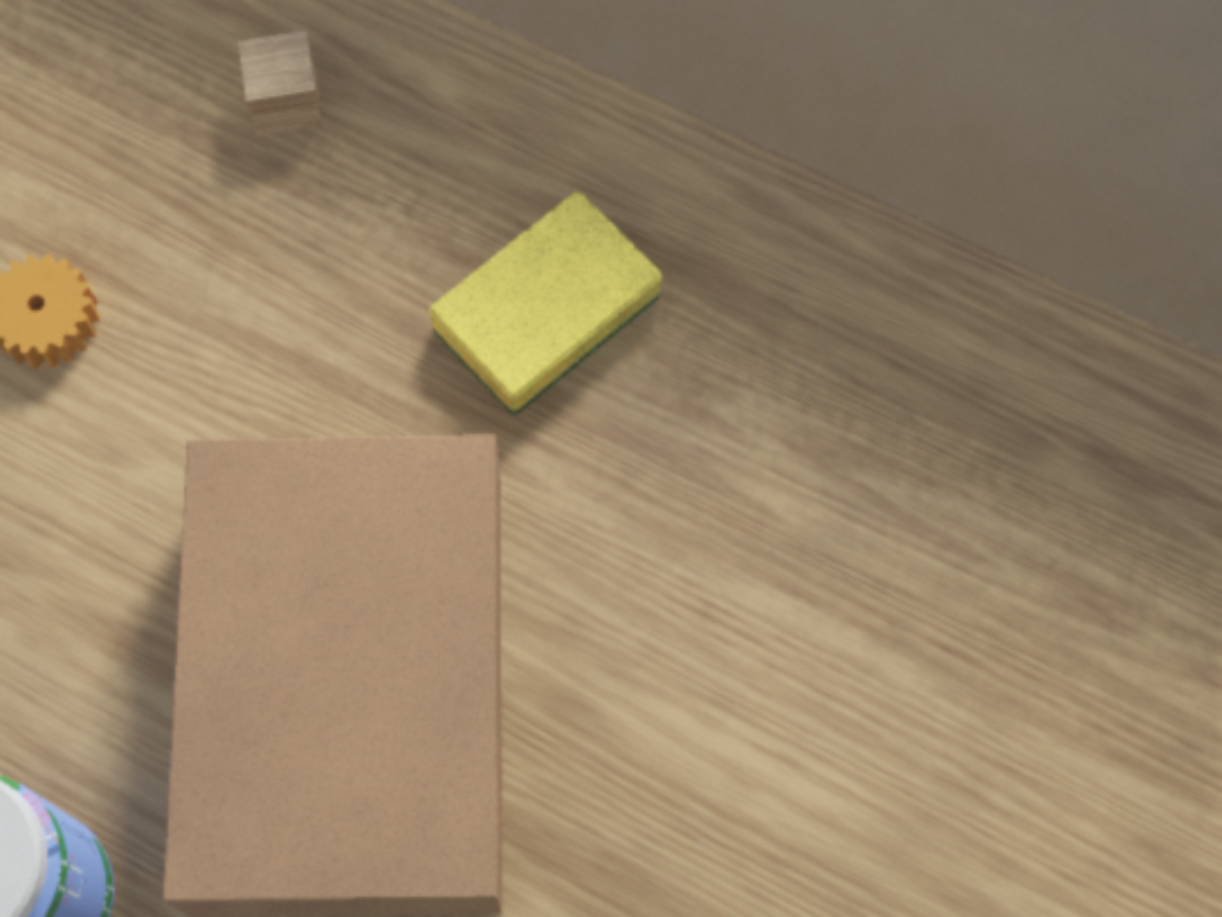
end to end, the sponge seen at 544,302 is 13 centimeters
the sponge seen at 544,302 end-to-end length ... 13 centimeters
